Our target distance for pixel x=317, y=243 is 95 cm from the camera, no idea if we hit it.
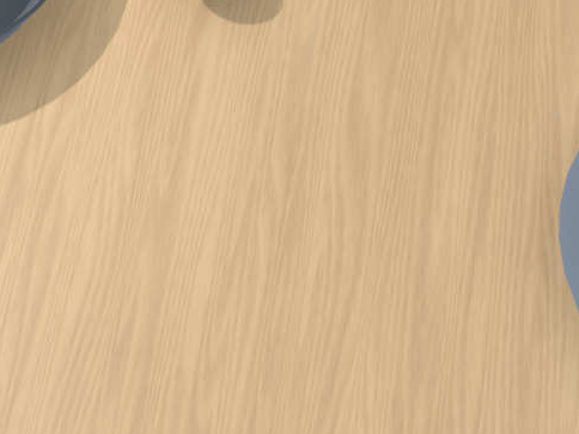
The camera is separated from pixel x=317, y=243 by 82 cm.
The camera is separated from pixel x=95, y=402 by 76 cm.
